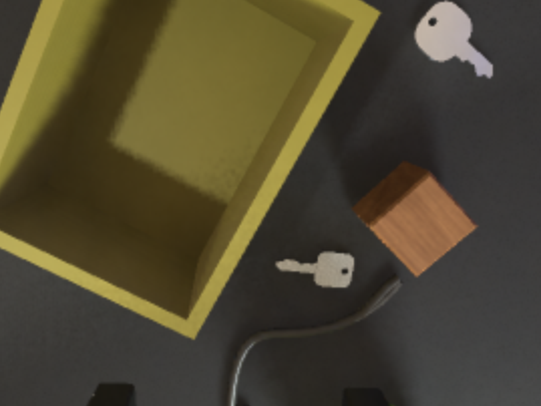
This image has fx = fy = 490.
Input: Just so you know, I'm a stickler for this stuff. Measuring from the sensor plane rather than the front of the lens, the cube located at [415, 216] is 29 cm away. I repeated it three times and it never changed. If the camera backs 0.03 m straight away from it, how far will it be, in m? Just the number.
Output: 0.32
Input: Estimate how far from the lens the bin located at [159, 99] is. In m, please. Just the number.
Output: 0.303
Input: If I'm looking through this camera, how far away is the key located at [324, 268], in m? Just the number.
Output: 0.337
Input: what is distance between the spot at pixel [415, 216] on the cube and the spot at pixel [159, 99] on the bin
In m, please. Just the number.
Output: 0.169
